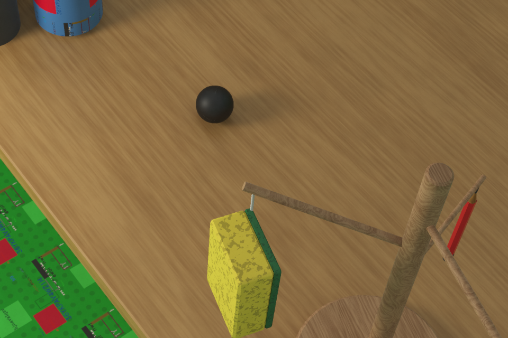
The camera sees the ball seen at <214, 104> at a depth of 115.2 centimeters.
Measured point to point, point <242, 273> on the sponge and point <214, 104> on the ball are 39.4 centimeters apart.
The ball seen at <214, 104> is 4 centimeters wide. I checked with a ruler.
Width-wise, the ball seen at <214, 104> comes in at 4 centimeters.
